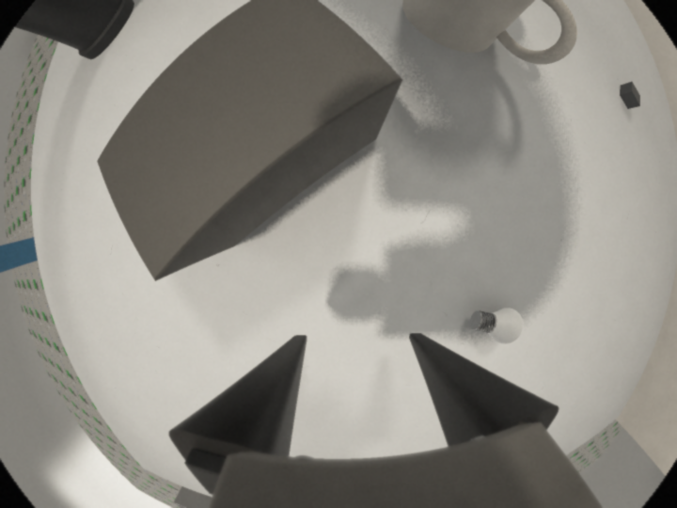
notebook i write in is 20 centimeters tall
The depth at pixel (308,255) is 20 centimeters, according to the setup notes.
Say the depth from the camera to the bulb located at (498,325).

18 centimeters

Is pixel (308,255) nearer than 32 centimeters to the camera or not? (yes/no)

yes

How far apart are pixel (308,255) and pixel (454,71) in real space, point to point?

21 centimeters

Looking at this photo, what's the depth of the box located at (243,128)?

8 centimeters

